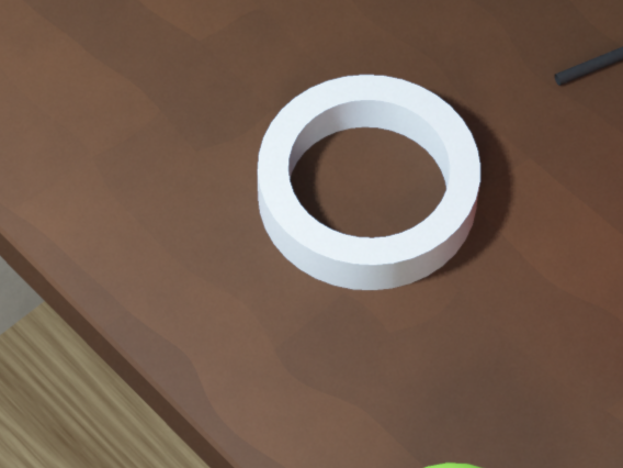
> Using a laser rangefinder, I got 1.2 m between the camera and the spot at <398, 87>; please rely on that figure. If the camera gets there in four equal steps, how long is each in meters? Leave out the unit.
0.3
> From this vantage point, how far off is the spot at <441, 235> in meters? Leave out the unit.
1.16
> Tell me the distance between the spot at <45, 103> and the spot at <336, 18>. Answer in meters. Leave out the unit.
0.13
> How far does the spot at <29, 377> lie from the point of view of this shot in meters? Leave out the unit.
1.89
